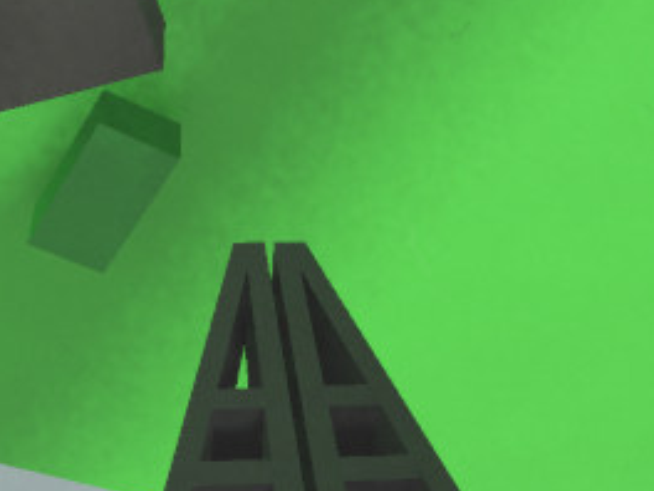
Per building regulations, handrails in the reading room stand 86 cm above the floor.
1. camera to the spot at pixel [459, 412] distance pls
38.6 cm
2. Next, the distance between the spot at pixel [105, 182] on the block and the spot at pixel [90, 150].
1.2 cm
